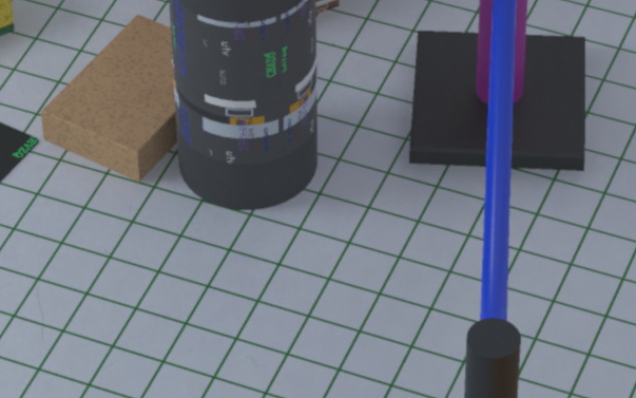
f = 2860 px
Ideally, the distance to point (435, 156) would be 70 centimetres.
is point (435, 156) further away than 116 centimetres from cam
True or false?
true
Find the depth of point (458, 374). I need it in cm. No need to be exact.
approximately 168 centimetres
